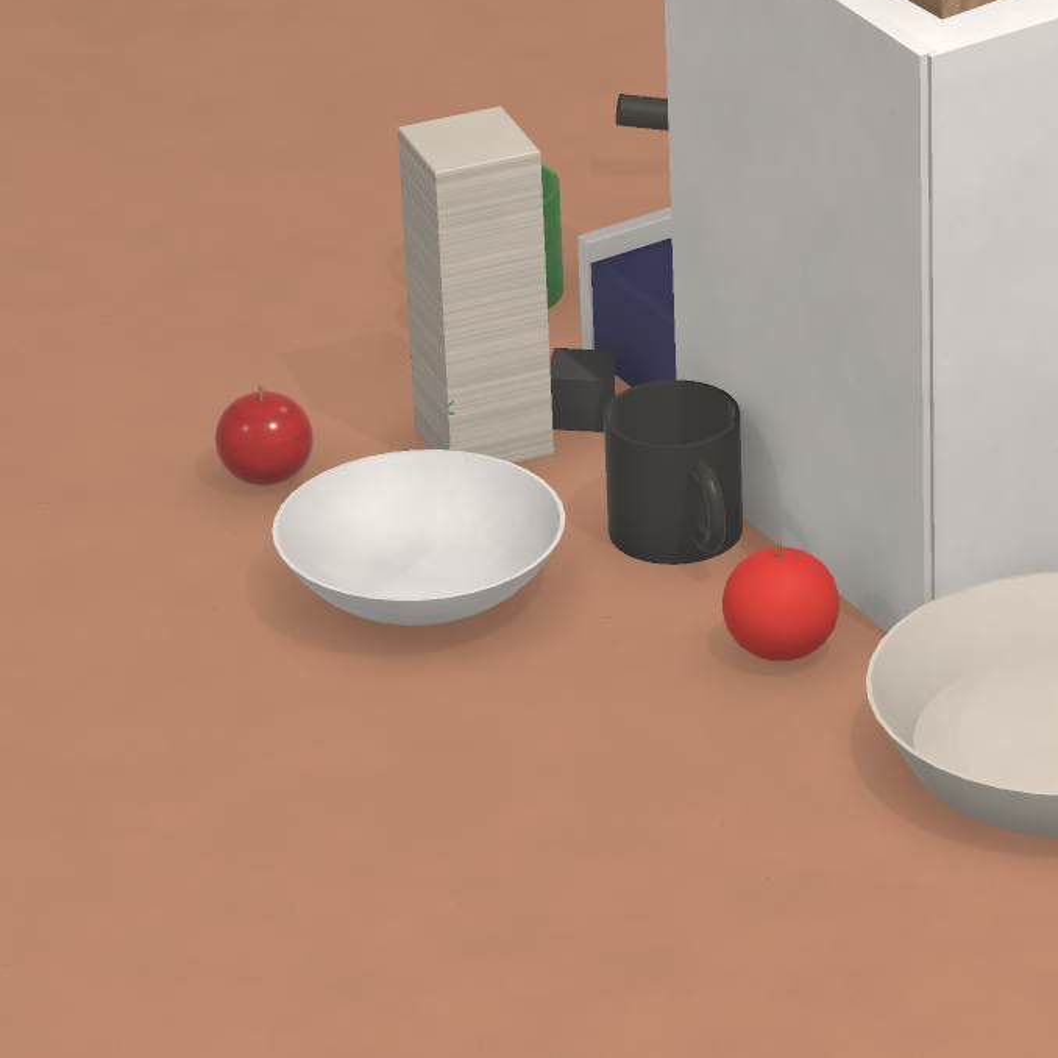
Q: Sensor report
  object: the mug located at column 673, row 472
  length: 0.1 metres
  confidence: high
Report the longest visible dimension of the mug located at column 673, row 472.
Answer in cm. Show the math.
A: Actual size ≈ 10.0 cm (as stated)
There's nothing to calculate: the length is 10.0 cm.
